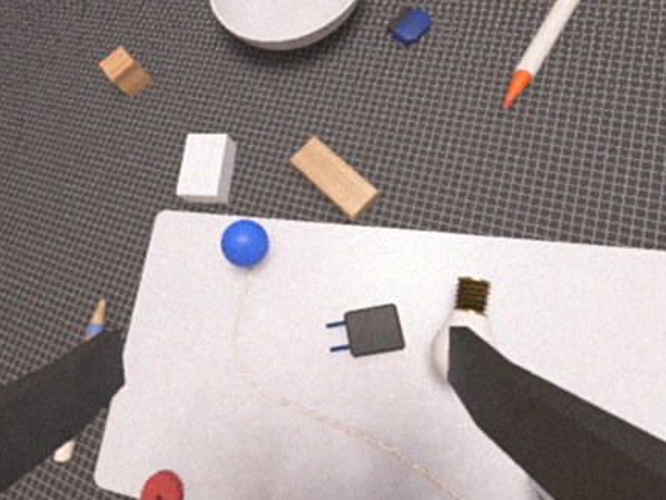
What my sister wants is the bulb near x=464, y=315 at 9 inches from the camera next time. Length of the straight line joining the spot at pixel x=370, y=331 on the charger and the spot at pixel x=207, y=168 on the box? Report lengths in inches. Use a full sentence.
Measured in 3D, the distance from the spot at pixel x=370, y=331 on the charger to the spot at pixel x=207, y=168 on the box is 8 inches.

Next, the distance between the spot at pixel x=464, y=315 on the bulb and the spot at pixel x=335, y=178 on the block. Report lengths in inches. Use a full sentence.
The direct distance between the spot at pixel x=464, y=315 on the bulb and the spot at pixel x=335, y=178 on the block works out to 6 inches.

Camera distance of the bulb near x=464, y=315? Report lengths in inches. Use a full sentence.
Relative to the camera, the bulb near x=464, y=315 sits at a depth of 10 inches.

